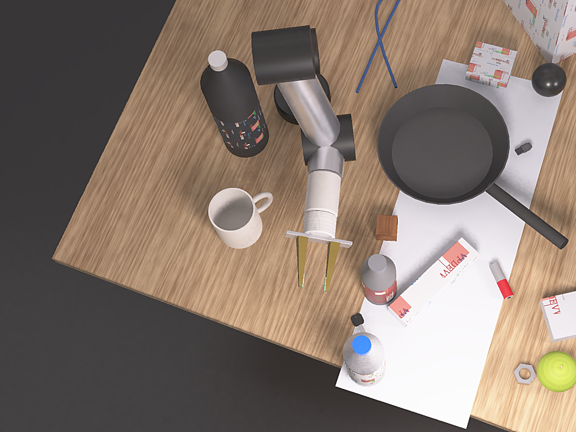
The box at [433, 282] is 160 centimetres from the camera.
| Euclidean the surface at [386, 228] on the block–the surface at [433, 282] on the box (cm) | 12 |
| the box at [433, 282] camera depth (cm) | 160 |
